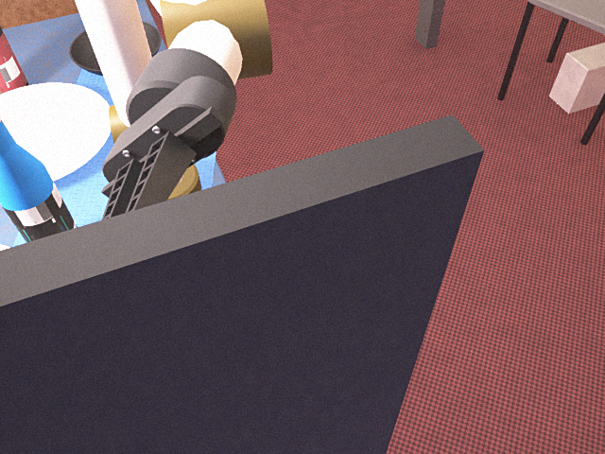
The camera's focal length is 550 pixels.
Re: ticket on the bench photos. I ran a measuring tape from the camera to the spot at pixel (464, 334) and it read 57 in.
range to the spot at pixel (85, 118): 30 in.
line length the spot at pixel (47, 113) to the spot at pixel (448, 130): 29 in.
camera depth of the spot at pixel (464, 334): 57 in.
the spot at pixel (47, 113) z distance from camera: 31 in.
